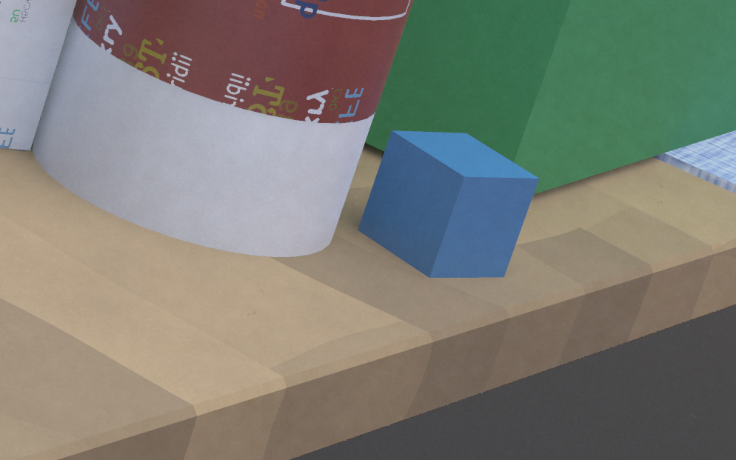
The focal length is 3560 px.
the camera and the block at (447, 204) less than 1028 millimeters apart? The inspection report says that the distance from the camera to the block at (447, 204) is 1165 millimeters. nope
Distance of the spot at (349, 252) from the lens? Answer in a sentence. The distance from the camera to the spot at (349, 252) is 1169 millimeters.
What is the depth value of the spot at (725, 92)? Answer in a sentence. Along the camera's viewing axis, the spot at (725, 92) is 1437 millimeters out.
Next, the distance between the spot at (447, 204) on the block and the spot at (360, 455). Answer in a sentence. The 3D distance between the spot at (447, 204) on the block and the spot at (360, 455) comes to 2705 millimeters.
